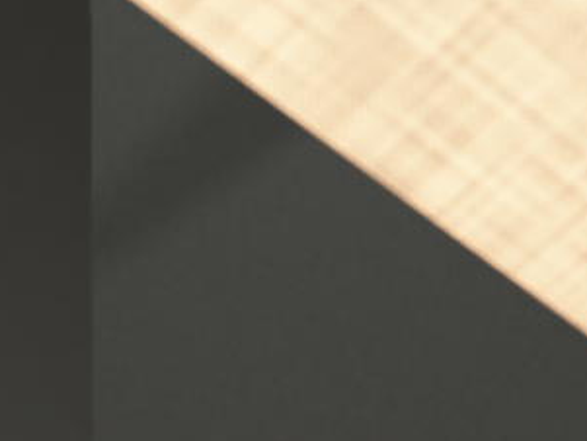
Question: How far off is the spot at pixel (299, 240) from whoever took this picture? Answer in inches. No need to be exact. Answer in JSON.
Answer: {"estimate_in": 57}

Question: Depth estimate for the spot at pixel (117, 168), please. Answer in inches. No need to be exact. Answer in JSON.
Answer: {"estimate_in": 54}

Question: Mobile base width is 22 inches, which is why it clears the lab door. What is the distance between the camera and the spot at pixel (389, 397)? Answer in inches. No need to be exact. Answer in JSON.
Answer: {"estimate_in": 62}

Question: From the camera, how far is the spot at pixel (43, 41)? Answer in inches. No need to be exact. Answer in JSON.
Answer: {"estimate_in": 40}

